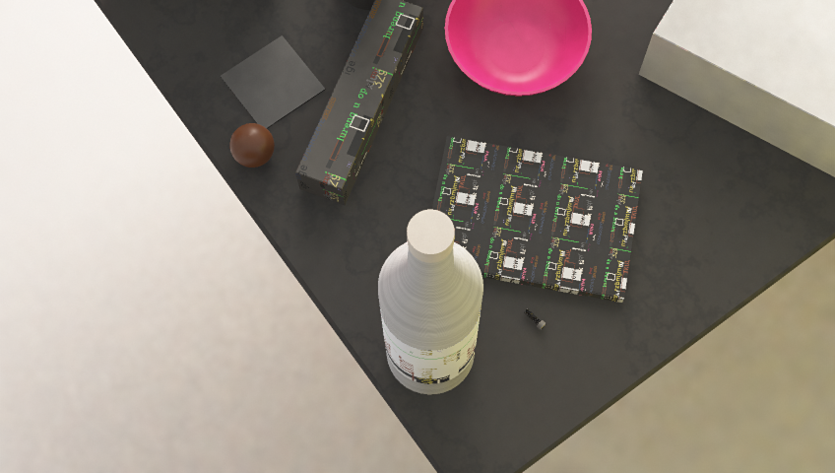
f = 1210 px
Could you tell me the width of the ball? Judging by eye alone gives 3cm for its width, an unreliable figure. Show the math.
Distance from the camera ≈ 107.3 cm
Opposite edges: (232, 135), (271, 154)
Size in the image = √((271 − 232)² + (154 − 135)²) = 43 px
True size = distance from the camera × size in the image / focal length = 107.3 × 43 / 1210 = 3.8 cm
